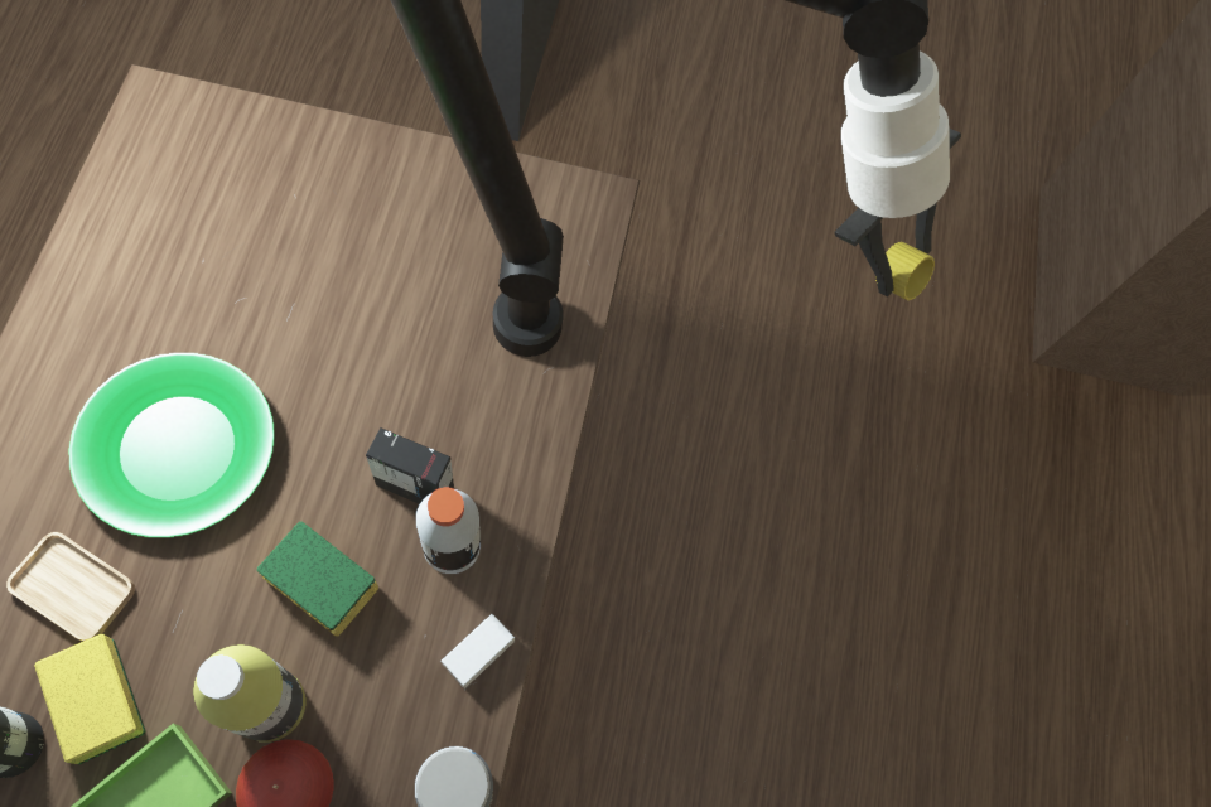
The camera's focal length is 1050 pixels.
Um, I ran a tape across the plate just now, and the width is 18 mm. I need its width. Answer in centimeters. I think there's been a mix-up: it looks like 18.3 cm, not 18 mm.
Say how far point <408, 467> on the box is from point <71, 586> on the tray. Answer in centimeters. 32.5 cm
